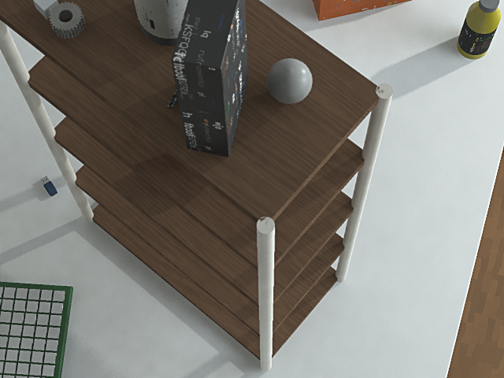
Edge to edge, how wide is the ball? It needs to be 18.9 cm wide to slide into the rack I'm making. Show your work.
Depth ≈ 97.0 cm
Endpoints: (273, 65), (305, 96)
Span in pixels = √((305 − 273)² + (96 − 65)²) = 45 px
Focal length ≈ 1040 px
True span = depth × span in pixels ÷ focal length = 97.0 × 45 ÷ 1040 = 4.2 cm
